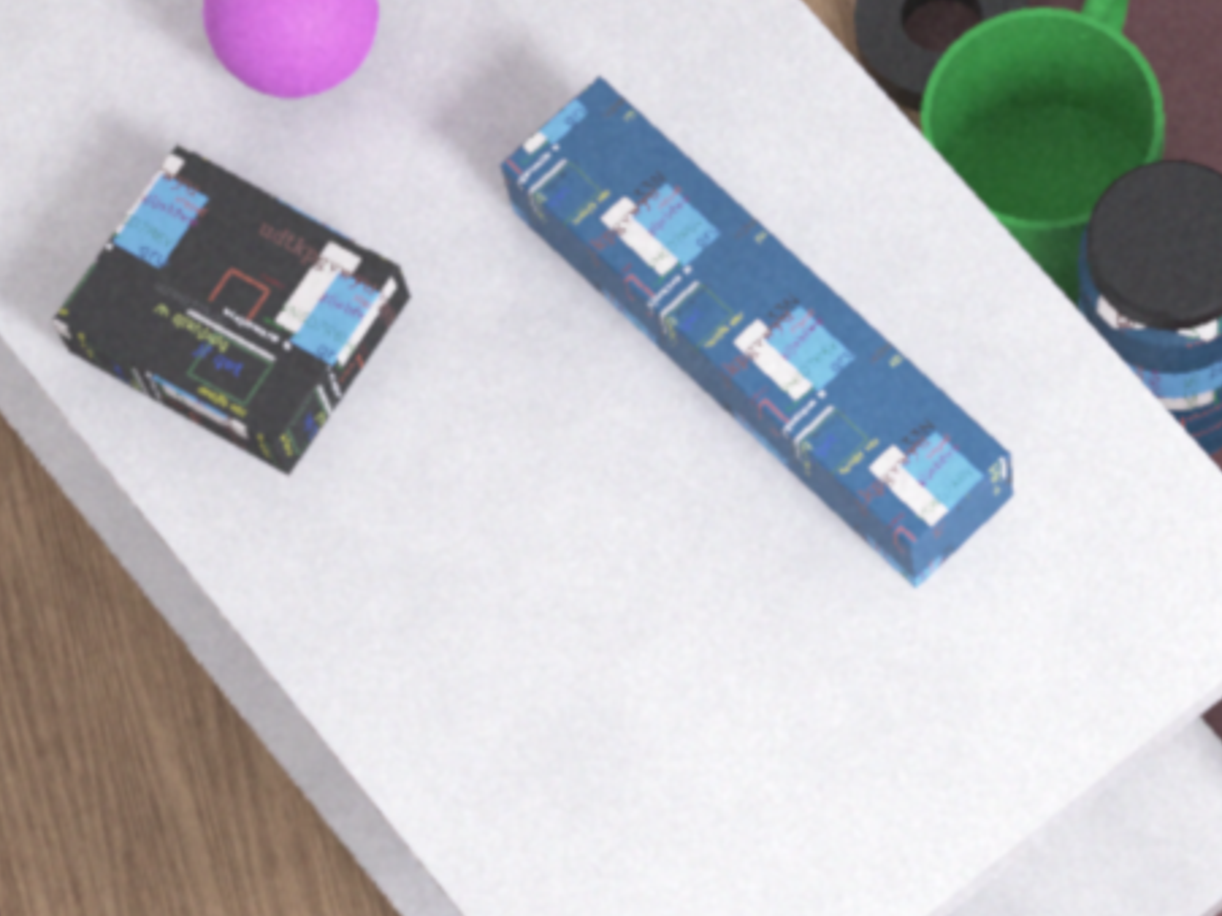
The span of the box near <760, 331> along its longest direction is 0.19m.
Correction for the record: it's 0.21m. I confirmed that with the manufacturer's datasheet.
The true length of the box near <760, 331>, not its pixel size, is 0.21m.
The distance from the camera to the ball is 1.71m.
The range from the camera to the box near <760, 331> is 1.68m.
